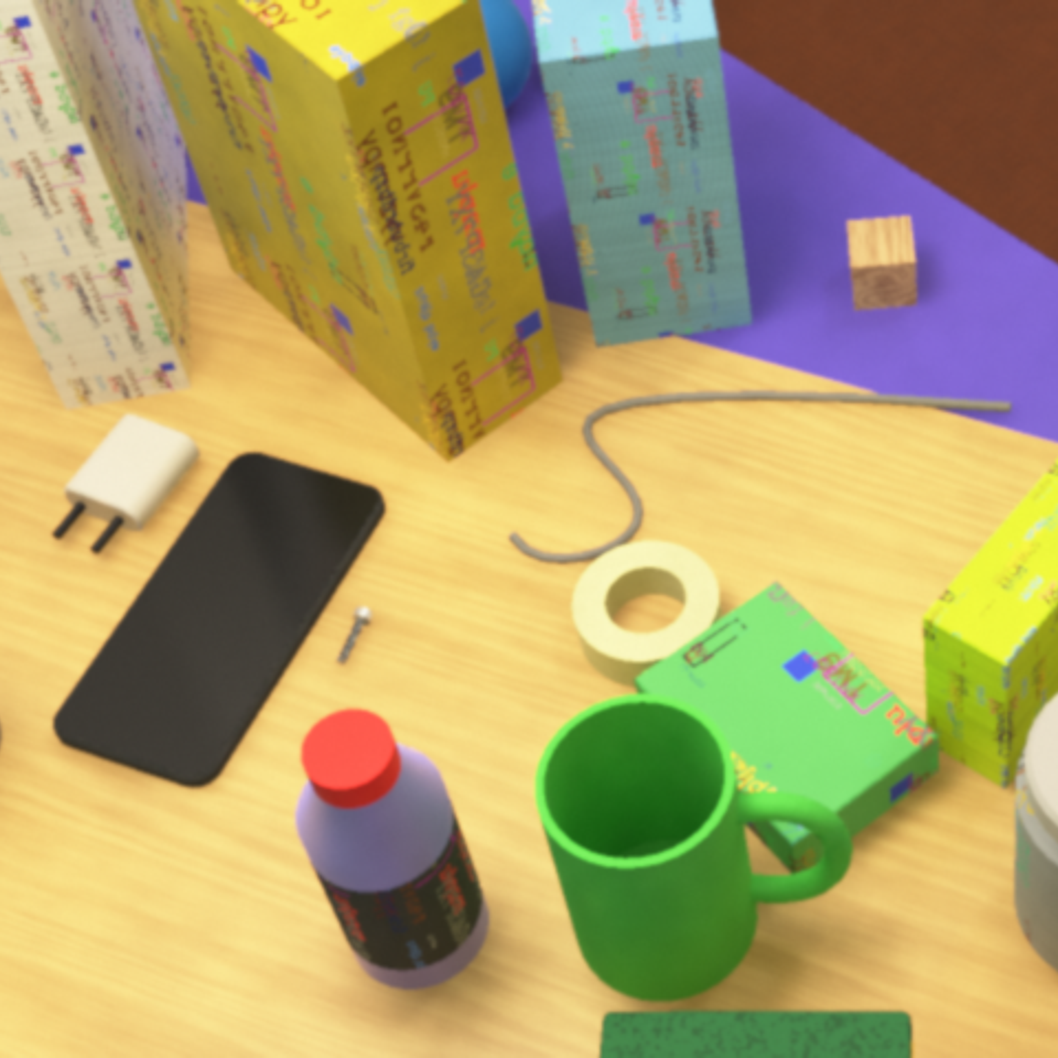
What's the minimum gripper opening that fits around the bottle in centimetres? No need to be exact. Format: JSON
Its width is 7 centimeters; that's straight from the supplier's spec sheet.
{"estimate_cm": 7}

